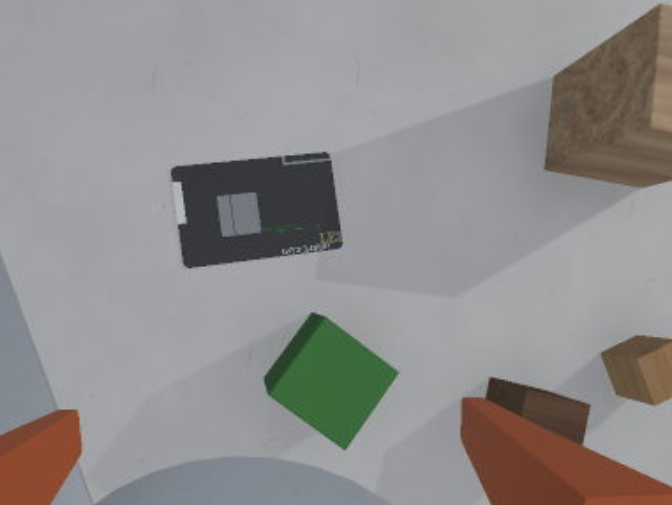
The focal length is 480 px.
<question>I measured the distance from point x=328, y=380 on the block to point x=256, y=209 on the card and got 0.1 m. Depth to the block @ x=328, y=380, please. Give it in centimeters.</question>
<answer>21.8 centimetres</answer>
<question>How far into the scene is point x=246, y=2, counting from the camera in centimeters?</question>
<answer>26.9 centimetres</answer>
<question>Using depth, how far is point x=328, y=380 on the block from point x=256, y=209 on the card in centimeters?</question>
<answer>10 centimetres</answer>
